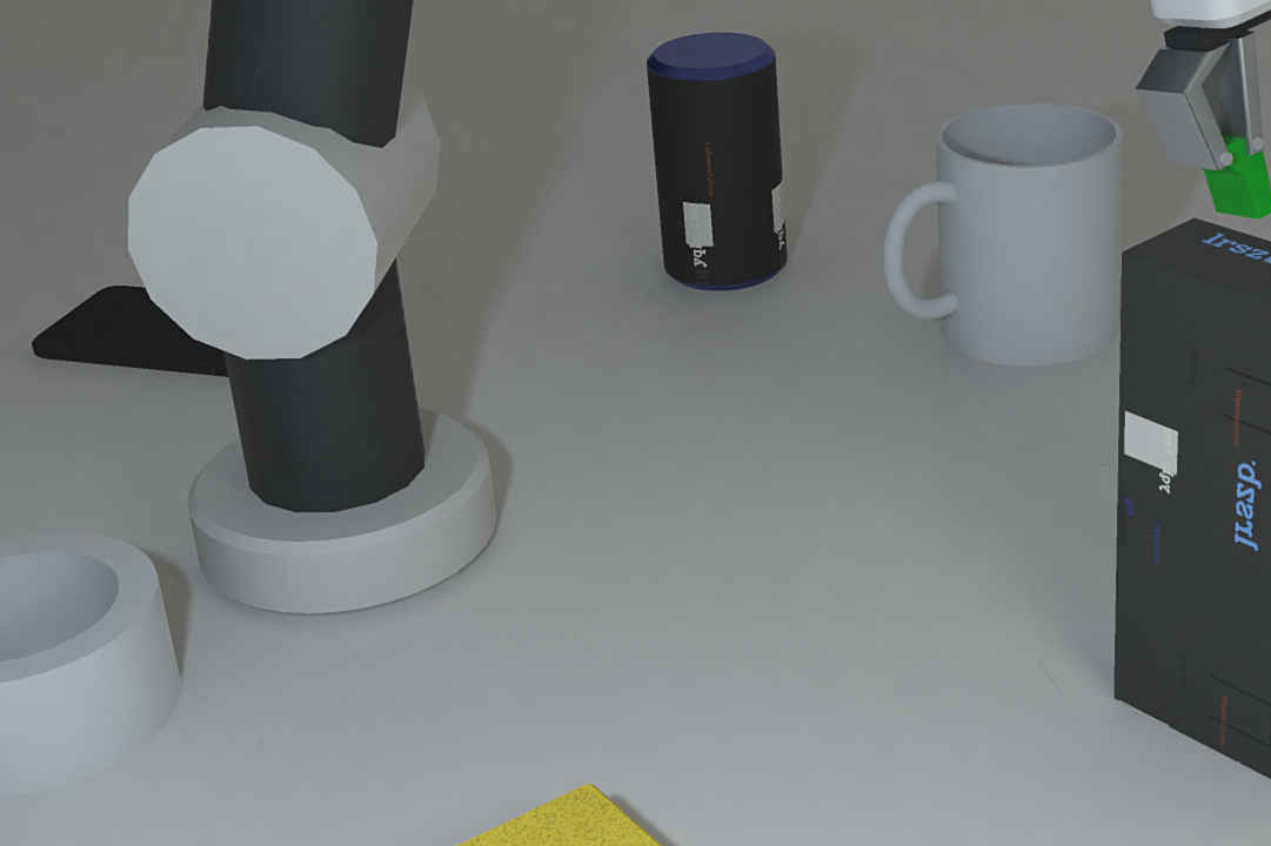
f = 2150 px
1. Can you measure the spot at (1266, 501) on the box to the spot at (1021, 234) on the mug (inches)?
12.8 in.
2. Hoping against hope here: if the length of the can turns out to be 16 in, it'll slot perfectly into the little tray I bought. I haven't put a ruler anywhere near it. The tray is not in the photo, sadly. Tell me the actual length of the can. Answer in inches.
5.2 in.
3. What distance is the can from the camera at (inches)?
42.9 in.
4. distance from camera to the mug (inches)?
39.2 in.
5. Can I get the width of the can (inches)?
2.5 in.
